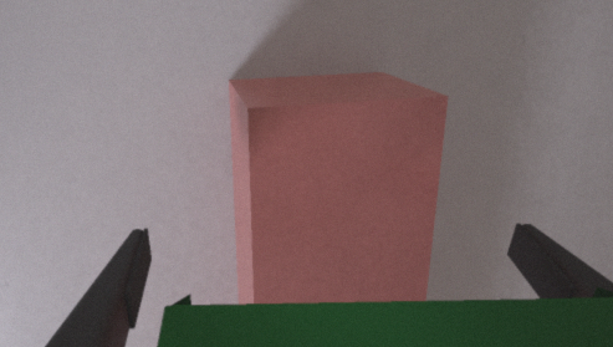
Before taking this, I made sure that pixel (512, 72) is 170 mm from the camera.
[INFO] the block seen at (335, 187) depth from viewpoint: 122 mm.
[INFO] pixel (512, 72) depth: 170 mm.
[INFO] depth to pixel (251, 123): 112 mm.
